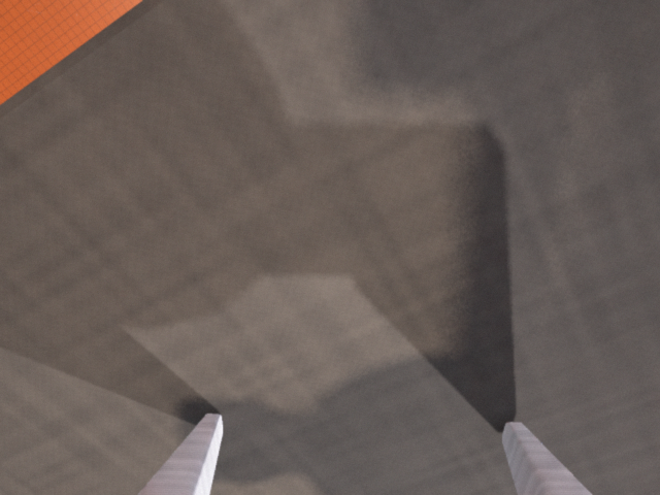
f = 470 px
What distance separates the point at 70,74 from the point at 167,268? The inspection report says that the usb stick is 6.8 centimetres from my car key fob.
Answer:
4 centimetres
